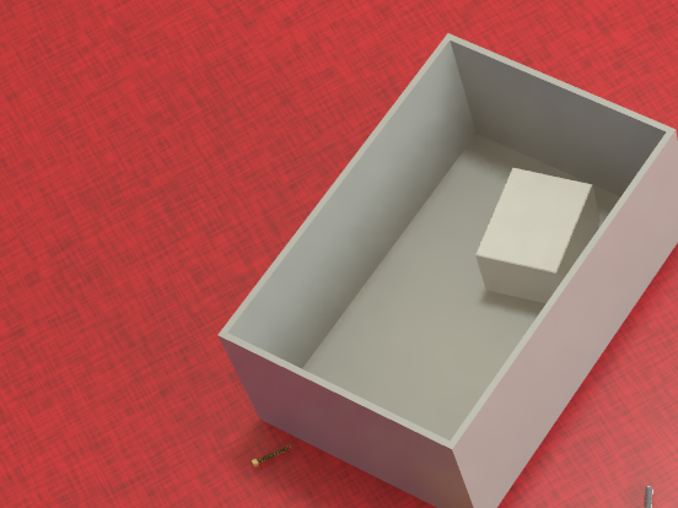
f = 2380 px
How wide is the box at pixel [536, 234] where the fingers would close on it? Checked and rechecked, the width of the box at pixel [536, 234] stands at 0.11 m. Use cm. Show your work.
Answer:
True size = 11.0 cm (given)
No estimate is needed, so the answer is 11.0 cm.
